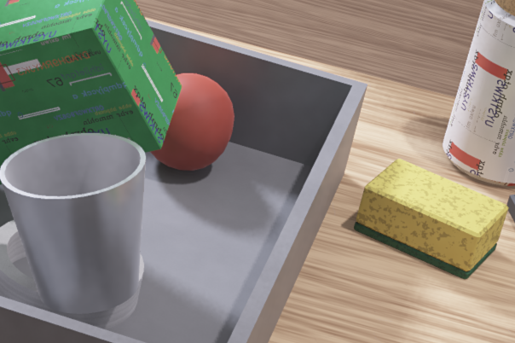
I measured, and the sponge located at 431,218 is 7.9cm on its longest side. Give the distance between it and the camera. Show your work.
Physical span ≈ 7.9 cm (given)
Edge pixels: (364, 189), (496, 246)
Apparent span = √((496 - 364)² + (246 - 189)²) = 144 px
Focal length ≈ 1890 px
Distance = focal length × physical span / apparent span = 1890 × 7.9 / 144 = 103.7 cm
